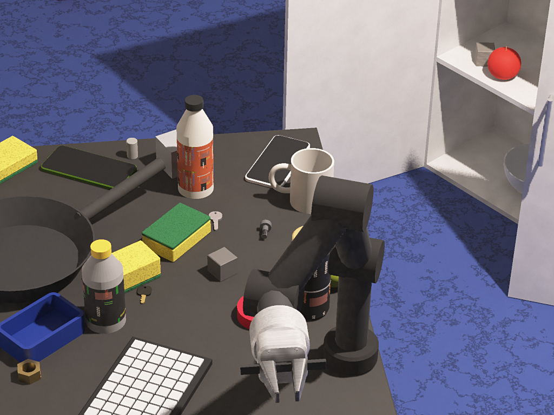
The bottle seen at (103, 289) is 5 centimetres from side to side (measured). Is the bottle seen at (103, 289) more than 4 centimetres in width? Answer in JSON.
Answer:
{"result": true}
